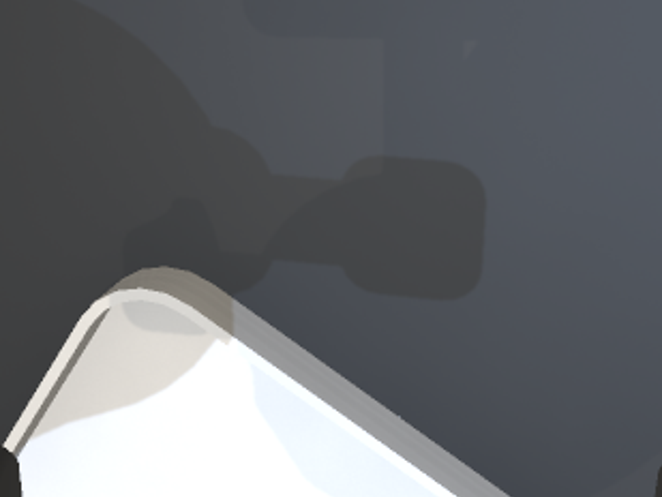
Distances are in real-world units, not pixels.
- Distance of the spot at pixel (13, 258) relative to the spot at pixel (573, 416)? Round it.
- 0.13 m
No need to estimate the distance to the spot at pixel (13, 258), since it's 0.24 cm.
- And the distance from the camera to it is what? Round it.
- That 0.24 cm doesn't fit this picture. I'd estimate 0.24 m.
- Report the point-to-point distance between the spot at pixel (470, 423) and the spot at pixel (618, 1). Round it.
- 0.09 m
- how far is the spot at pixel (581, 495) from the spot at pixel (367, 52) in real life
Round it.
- 0.1 m
